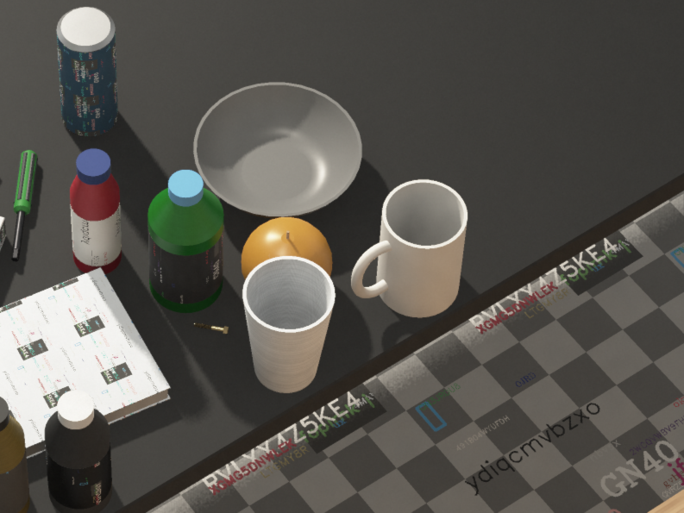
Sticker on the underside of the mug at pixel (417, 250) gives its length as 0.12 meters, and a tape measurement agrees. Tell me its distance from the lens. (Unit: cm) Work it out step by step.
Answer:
Real size: about 12.0 cm (from the question)
Edges: (393, 310), (445, 184)
Apparent size = sqrt((445 - 393)^2 + (310 - 184)^2) = 136 px
Focal length: about 3000 px
Distance = focal length * real size / apparent size = 3000 * 12.0 / 136 = 264.7 cm
